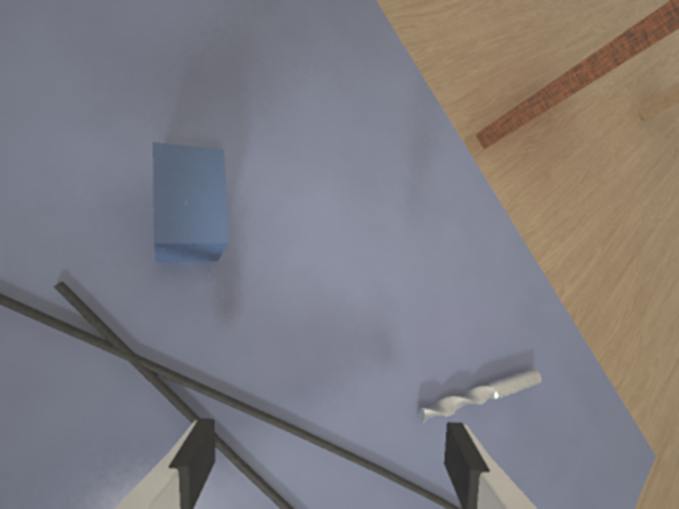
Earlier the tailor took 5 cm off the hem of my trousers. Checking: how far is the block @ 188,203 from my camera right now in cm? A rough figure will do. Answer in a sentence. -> The depth is 17 cm.
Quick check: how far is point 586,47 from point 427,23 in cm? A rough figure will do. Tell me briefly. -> Roughly 124 cm.
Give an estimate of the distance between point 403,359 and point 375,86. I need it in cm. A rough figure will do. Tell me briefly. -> 21 cm
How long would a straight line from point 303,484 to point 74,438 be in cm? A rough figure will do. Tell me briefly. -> 12 cm
